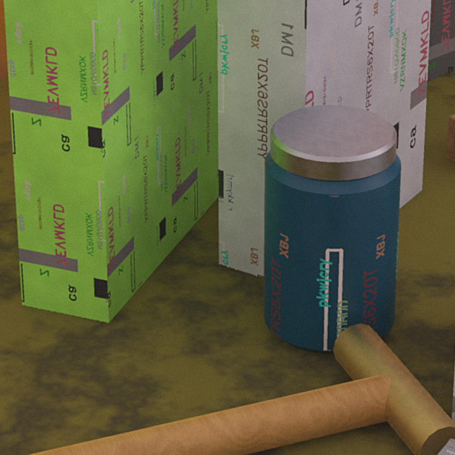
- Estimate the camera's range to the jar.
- 110.5 cm
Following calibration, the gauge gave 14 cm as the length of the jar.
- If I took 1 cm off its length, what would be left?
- 13 cm
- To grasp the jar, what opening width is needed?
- 7.5 cm
